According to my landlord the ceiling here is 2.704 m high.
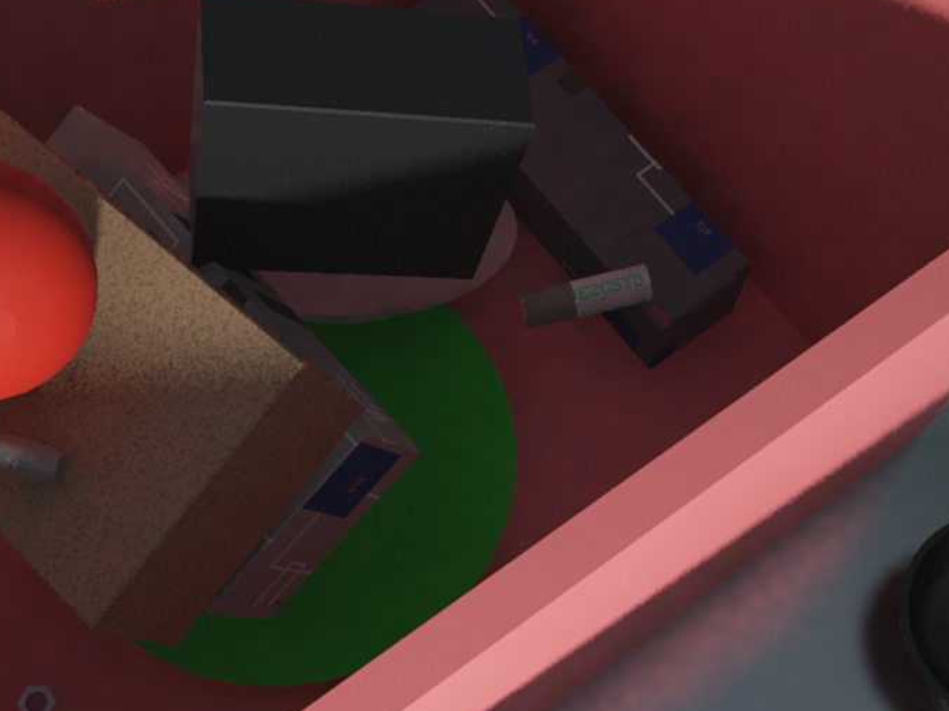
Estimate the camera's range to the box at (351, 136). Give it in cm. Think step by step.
True size ≈ 9.8 cm
Edge pixels: (192, 128), (524, 149)
Size in the image = √((524 - 192)² + (149 - 128)²) = 333 px
Focal length ≈ 1300 px
Distance from the camera = focal length · true size / size in the image = 1300 · 9.8 / 333 = 38.3 cm
